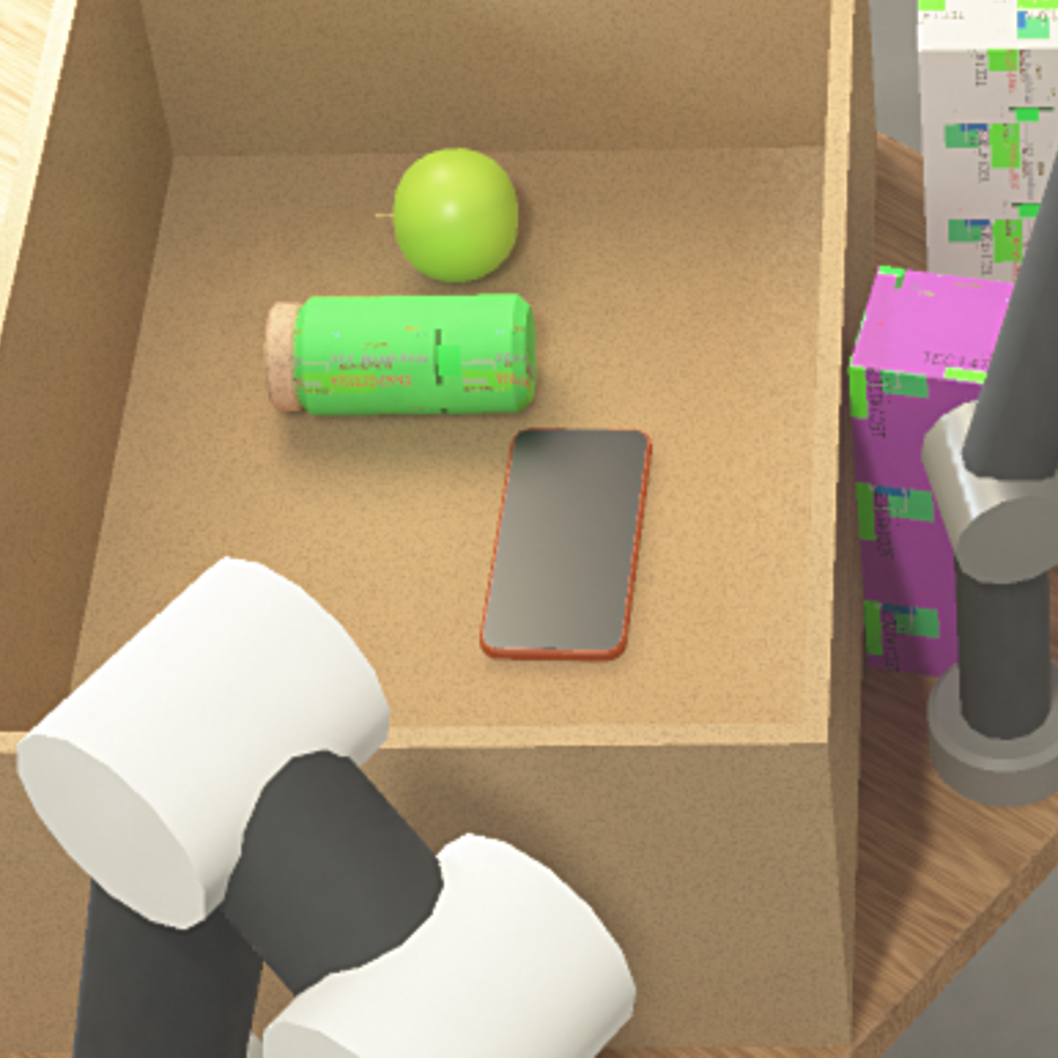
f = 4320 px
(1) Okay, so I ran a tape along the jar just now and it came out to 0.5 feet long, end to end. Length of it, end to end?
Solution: 0.5 feet
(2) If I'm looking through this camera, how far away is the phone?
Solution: 7.9 feet
